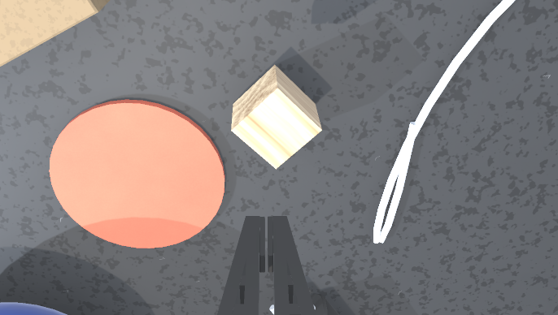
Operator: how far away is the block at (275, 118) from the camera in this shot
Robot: 224 millimeters.
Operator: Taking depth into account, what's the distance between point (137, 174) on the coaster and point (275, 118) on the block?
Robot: 86 millimeters.
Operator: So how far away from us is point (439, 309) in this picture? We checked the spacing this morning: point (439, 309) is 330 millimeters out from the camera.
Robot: 330 millimeters.
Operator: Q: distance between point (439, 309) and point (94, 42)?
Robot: 259 millimeters.
